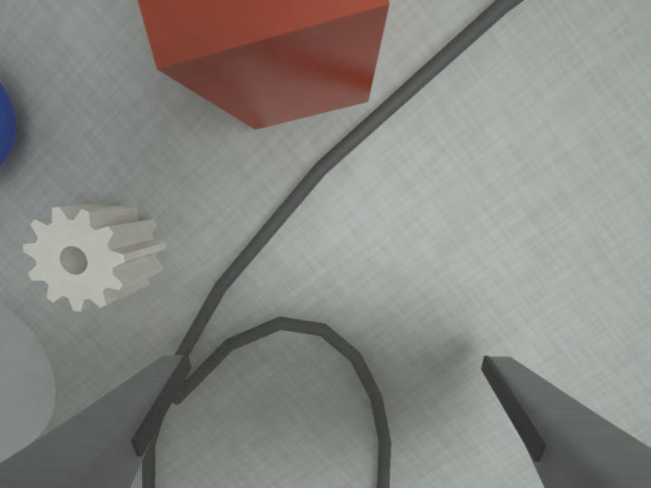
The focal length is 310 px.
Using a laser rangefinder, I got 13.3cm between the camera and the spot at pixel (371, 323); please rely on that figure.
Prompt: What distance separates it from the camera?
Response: 13.3cm.

